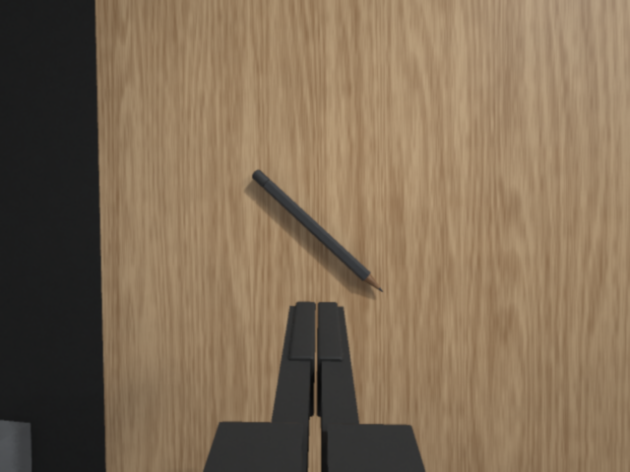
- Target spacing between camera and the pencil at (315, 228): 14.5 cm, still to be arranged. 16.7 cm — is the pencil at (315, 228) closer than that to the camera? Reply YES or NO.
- NO
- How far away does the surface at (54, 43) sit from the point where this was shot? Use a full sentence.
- Along the camera's viewing axis, the surface at (54, 43) is 118.9 cm out.
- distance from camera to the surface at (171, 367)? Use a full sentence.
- The surface at (171, 367) sits 23.3 cm from the camera.
